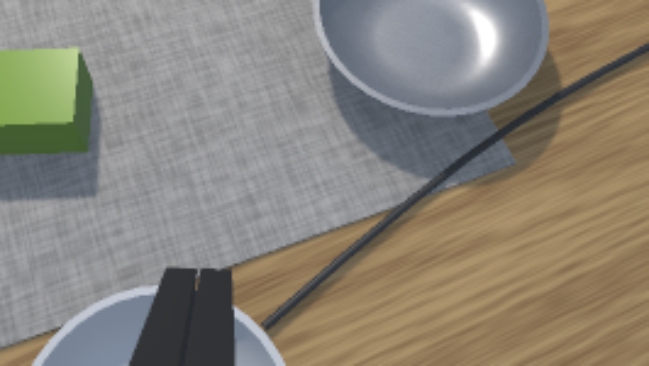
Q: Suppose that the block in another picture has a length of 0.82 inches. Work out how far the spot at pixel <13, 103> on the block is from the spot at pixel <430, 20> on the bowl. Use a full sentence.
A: The distance from the spot at pixel <13, 103> on the block to the spot at pixel <430, 20> on the bowl is 7.5 inches.
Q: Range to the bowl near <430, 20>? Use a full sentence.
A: The distance between the lens and the bowl near <430, 20> is 13 inches.
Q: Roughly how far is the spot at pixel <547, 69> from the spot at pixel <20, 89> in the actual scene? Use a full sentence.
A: As the crow flies, the spot at pixel <547, 69> to the spot at pixel <20, 89> is 9.3 inches.
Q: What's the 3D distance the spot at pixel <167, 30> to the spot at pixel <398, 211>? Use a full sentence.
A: Measured point to point, the spot at pixel <167, 30> and the spot at pixel <398, 211> are 5.3 inches apart.
